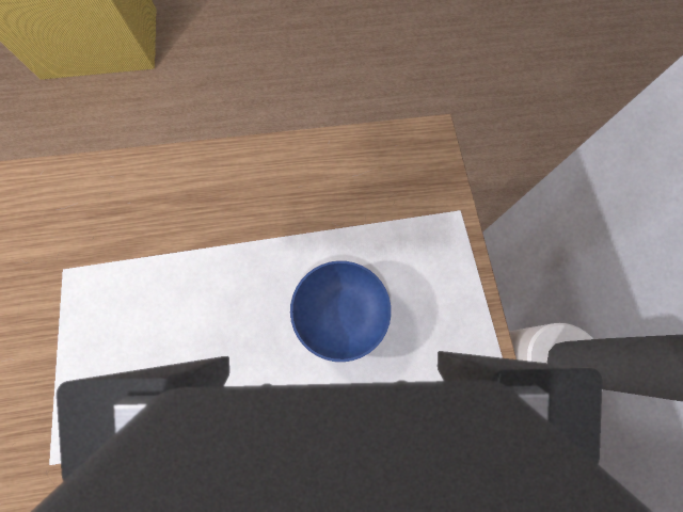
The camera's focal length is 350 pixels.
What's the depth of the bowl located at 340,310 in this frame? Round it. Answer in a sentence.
The bowl located at 340,310 has a depth from the camera of 0.42 m.
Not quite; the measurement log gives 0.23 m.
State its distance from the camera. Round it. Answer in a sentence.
The bowl located at 340,310 is at a depth of 0.23 m.
